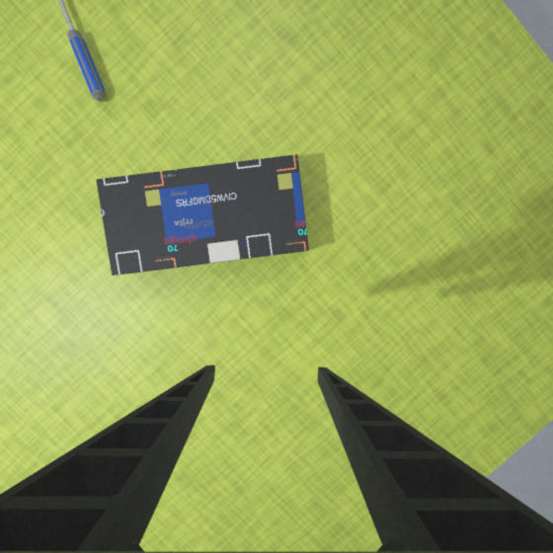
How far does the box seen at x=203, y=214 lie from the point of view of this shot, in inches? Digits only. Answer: 9.6
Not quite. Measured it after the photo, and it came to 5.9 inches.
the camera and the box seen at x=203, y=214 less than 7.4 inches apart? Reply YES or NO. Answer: YES.
